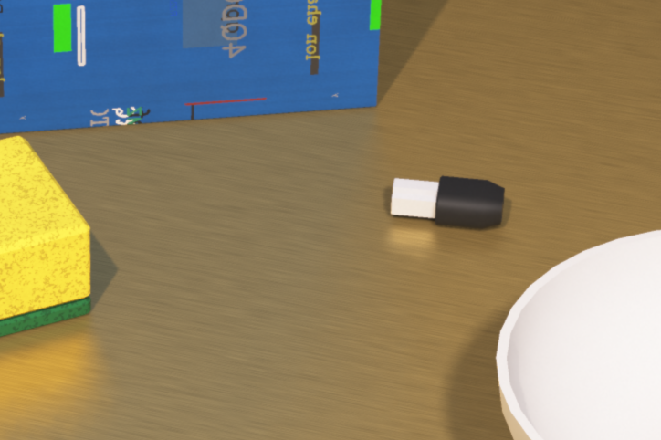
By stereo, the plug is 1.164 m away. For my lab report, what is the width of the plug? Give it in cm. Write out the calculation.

Depth ≈ 116.4 cm (your figure)
Edge pixels: (445, 226), (449, 176)
Apparent size = √((449 - 445)² + (226 - 176)²) = 50 px
Focal length ≈ 3490 px
True size = depth × apparent size / focal length = 116.4 × 50 / 3490 = 1.7 cm
